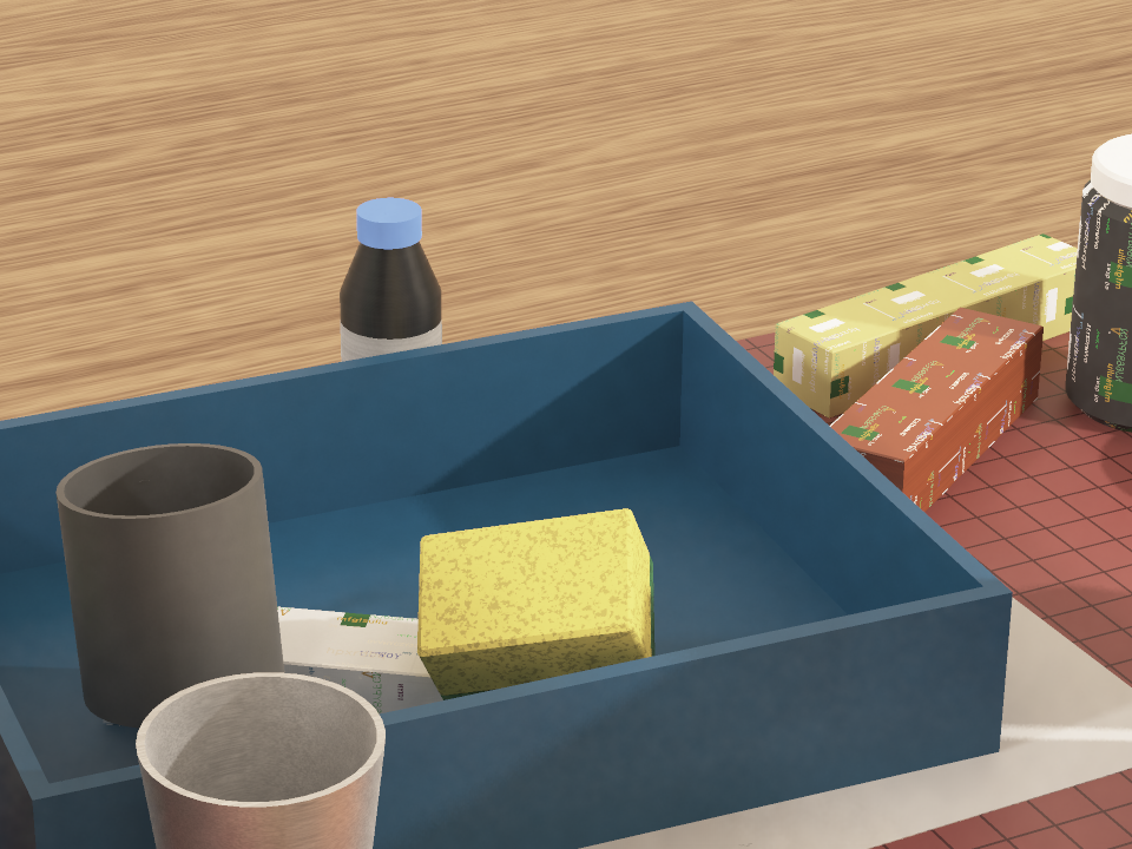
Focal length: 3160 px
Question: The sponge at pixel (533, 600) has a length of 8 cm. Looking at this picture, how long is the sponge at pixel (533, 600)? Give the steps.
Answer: Actual size = 8.0 cm (given)
Answer: 8.0 cm
